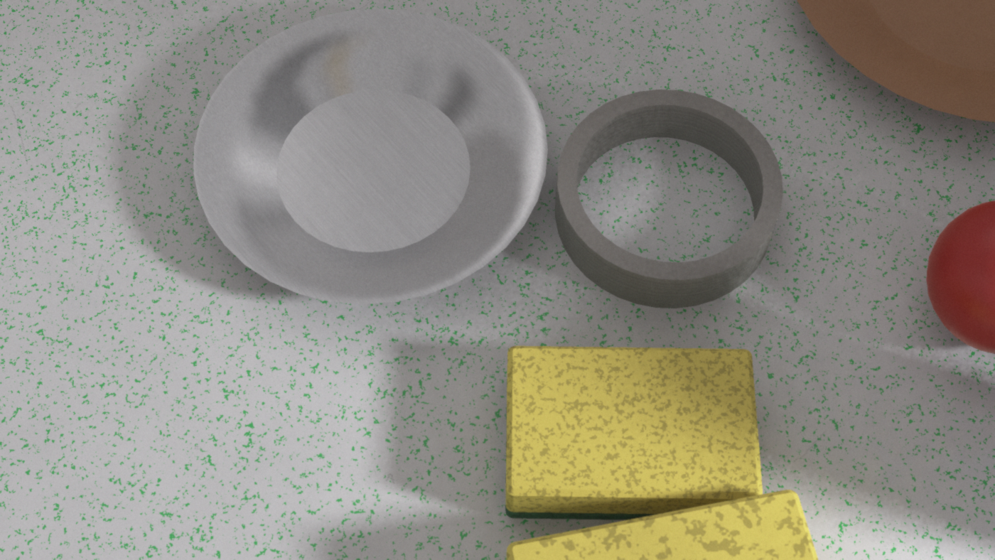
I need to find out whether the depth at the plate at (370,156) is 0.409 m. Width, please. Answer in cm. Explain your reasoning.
Distance ≈ 61.3 cm
Endpoints: (197, 191), (544, 121)
Size in pixels = √((544 - 197)² + (191 - 121)²) = 354 px
Focal length ≈ 1480 px
True size = distance × size in pixels / focal length = 61.3 × 354 / 1480 = 14.7 cm
